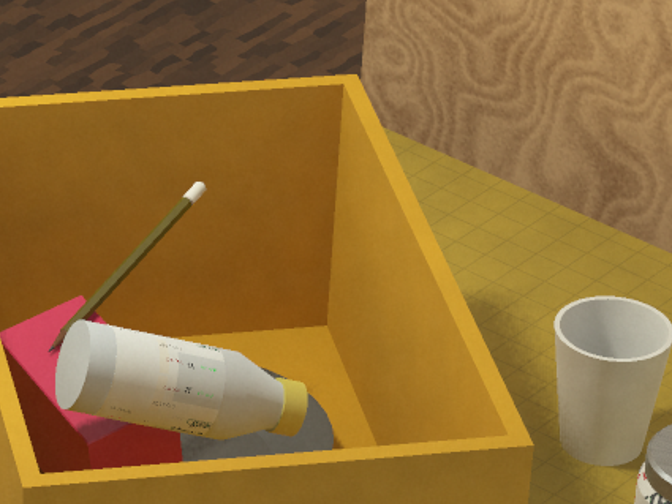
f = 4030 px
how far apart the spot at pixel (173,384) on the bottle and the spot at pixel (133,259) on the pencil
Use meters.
~0.14 metres

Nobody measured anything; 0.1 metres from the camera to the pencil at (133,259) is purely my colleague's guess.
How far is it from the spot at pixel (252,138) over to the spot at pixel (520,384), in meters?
~0.22 metres

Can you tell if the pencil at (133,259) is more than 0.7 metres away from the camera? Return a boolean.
True

